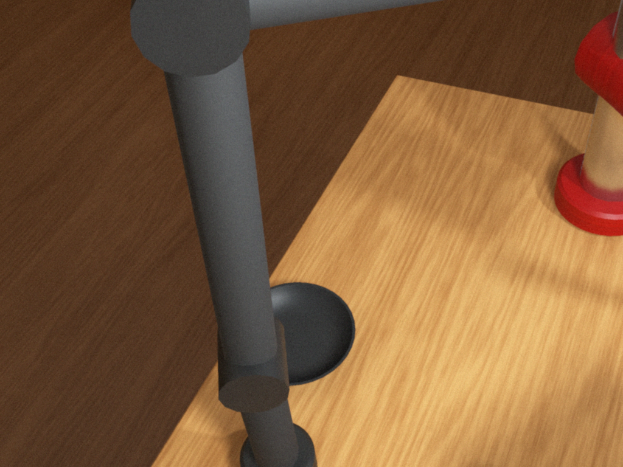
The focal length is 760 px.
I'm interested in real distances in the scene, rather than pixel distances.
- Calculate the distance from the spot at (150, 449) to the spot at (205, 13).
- 1.475 metres
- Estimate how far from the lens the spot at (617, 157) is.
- 0.803 metres
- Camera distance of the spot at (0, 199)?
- 2.247 metres
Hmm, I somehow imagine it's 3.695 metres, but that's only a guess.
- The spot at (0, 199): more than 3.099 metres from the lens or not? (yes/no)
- no
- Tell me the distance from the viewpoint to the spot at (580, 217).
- 0.857 metres
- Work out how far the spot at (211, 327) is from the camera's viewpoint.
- 1.86 metres
